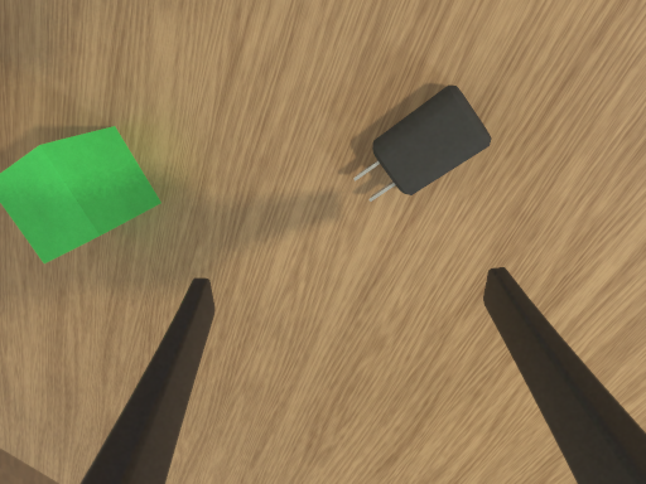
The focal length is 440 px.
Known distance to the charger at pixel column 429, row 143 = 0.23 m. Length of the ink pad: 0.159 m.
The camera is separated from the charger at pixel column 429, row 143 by 0.23 m.
